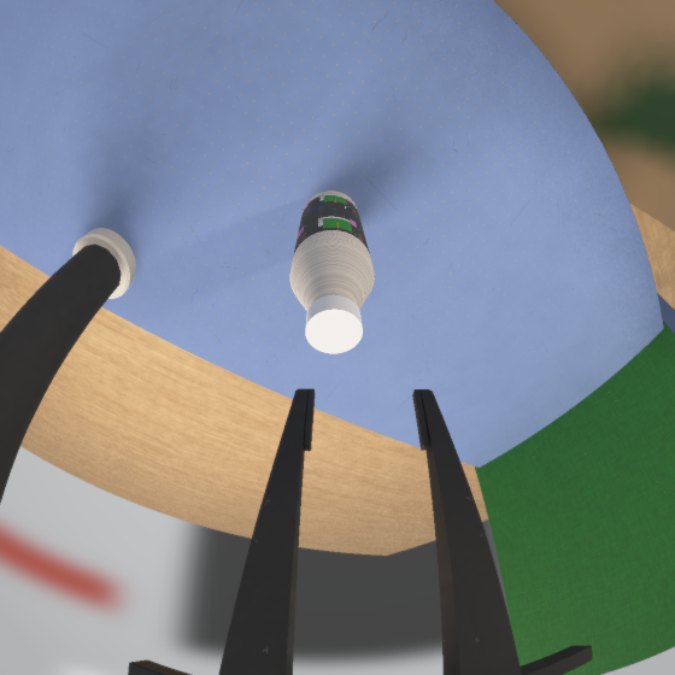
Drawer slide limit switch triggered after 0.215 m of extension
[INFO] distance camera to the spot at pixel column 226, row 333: 0.396 m.
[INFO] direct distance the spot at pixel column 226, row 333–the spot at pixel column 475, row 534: 0.374 m.
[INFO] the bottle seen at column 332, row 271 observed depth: 0.179 m.
